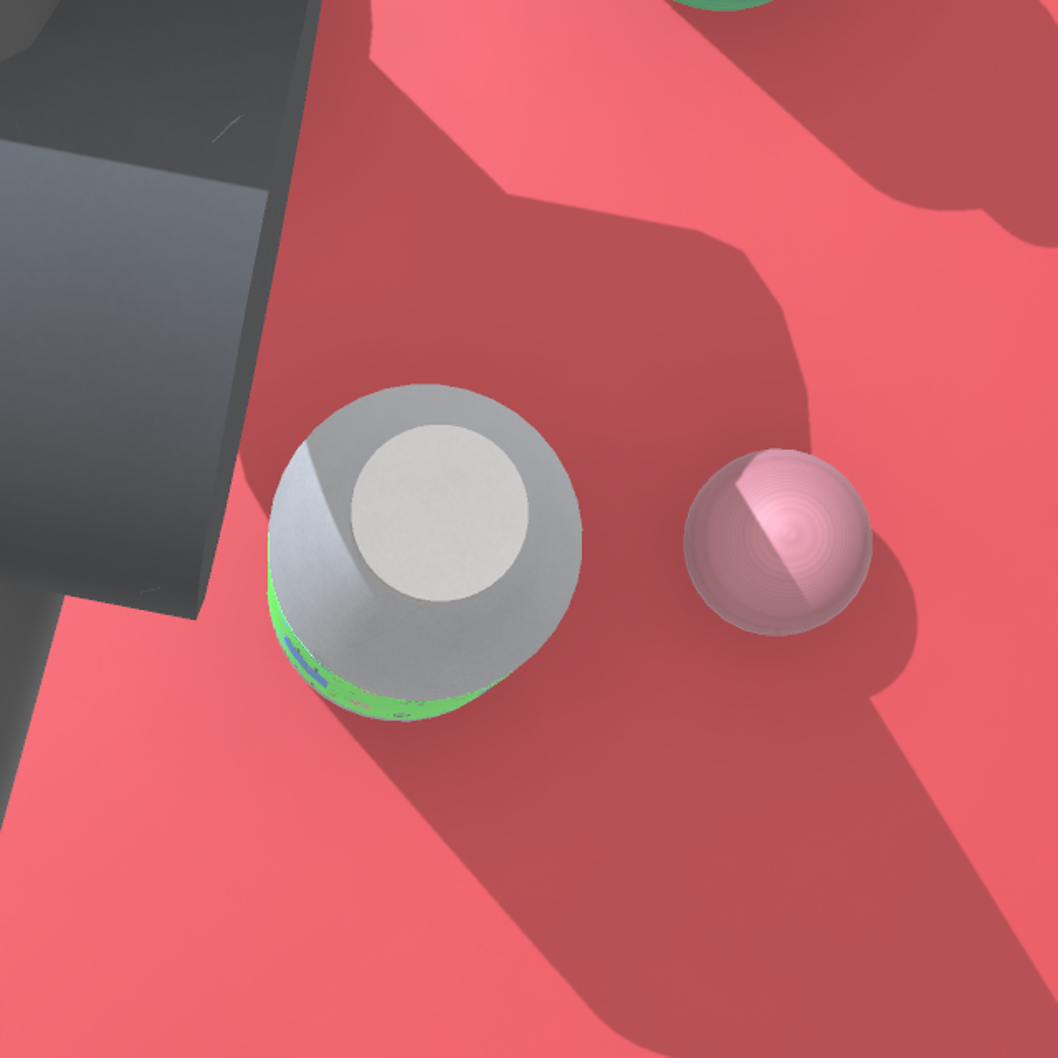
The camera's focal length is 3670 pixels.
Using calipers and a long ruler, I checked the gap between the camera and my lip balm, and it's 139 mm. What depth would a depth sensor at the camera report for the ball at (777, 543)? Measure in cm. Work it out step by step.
Physical size: about 3.9 cm
Endpoints: (703, 596), (853, 488)
Size in the image = sqrt((853 - 703)^2 + (596 - 488)^2) = 185 px
Depth = focal length * physical size / size in the image = 3670 * 3.9 / 185 = 77.4 cm
